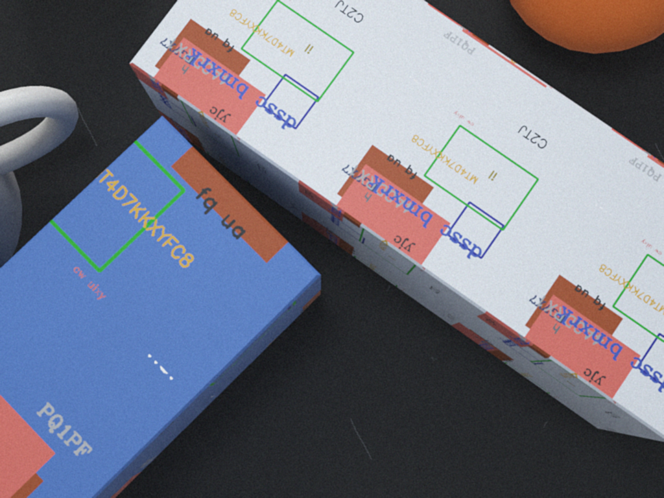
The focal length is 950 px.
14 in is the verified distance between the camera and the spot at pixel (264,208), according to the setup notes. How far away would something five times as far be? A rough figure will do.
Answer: 70 in
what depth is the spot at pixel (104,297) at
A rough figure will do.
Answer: 11 in
